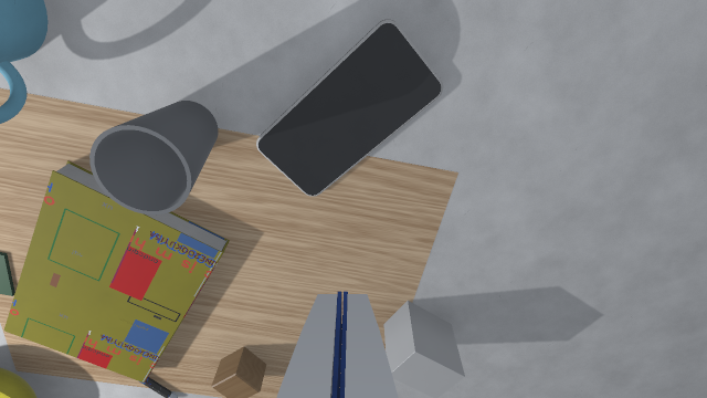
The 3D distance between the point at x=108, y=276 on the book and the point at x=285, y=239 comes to 0.184 metres.
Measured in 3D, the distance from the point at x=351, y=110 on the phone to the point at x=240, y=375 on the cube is 0.326 metres.
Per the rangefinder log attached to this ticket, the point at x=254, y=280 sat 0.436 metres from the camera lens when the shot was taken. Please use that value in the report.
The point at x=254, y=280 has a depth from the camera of 0.436 metres.
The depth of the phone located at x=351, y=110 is 0.334 metres.
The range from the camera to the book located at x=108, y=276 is 0.408 metres.
